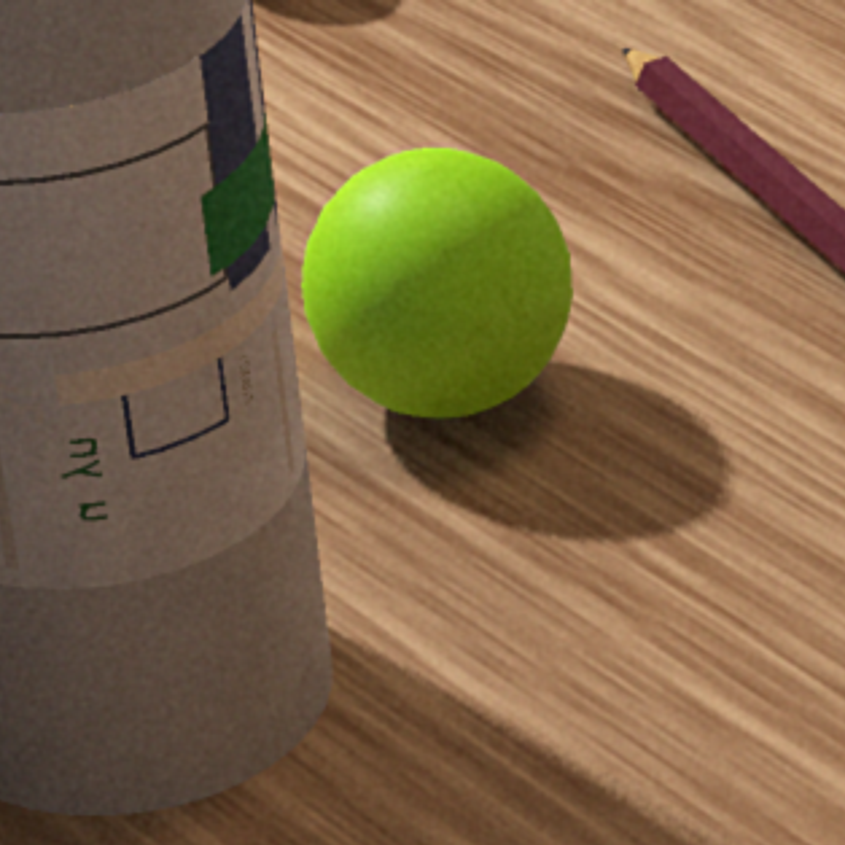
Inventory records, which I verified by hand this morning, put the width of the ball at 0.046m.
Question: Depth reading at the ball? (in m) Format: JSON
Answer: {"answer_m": 0.788}

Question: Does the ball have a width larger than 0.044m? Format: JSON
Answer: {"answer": true}

